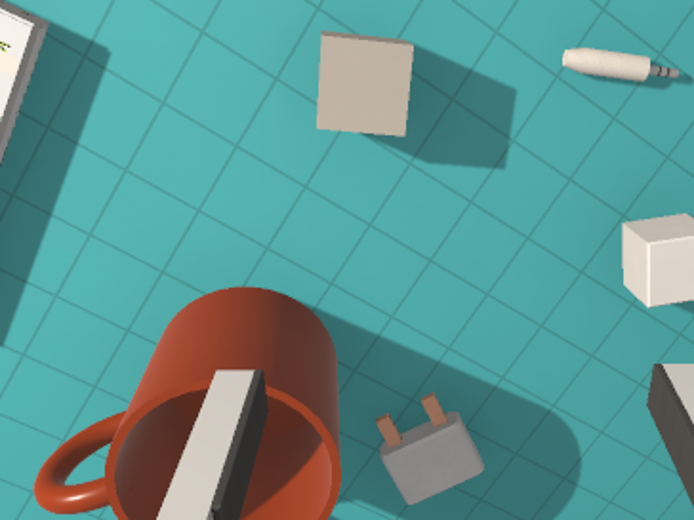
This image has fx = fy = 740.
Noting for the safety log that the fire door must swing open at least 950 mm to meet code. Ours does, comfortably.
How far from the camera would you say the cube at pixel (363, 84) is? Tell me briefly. Roughly 252 mm.
